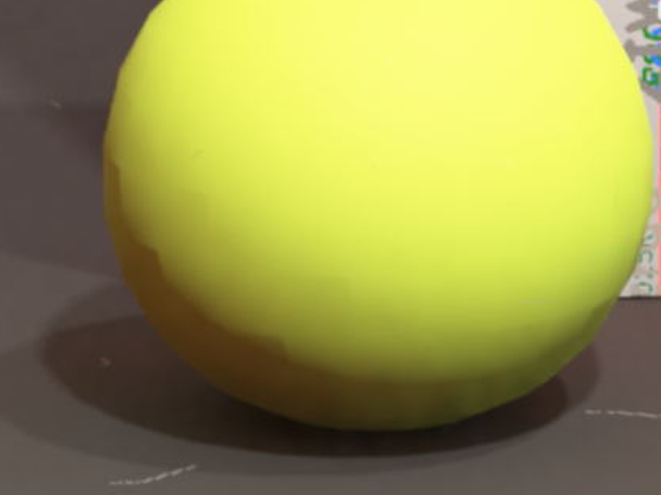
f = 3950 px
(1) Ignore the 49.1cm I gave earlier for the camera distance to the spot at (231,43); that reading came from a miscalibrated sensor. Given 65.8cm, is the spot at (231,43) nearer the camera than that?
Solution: Yes.
